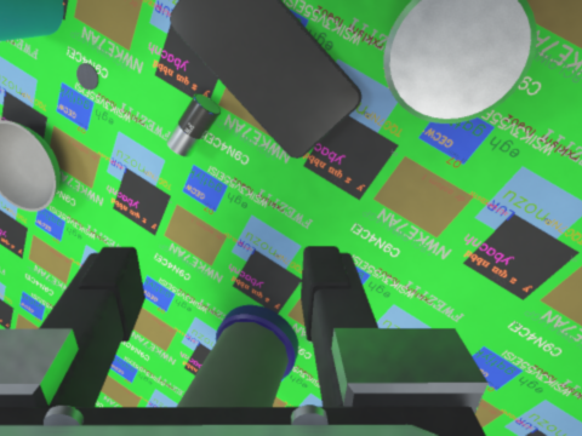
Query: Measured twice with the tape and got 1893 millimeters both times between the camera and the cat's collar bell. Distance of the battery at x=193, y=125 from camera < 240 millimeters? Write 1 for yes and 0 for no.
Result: 0
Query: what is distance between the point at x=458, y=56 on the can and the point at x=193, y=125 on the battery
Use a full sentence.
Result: From the point at x=458, y=56 on the can to the point at x=193, y=125 on the battery it is 198 millimeters.
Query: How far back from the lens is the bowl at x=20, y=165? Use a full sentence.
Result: The bowl at x=20, y=165 sits 415 millimeters from the camera.
